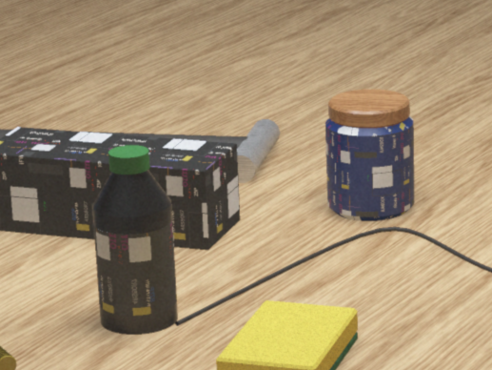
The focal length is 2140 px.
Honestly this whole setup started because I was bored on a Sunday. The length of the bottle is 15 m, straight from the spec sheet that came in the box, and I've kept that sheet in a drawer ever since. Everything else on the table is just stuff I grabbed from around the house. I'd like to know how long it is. 15 m can't be right. It looks like about 0.14 m.
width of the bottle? It's about 0.06 m across.
